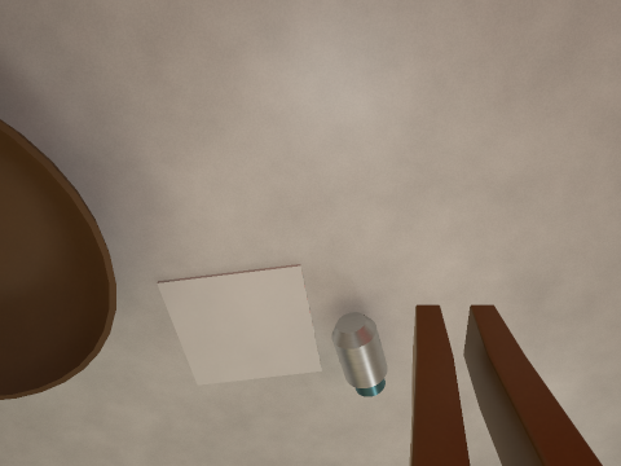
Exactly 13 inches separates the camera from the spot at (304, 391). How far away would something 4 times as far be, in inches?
That comes to 52 inches.
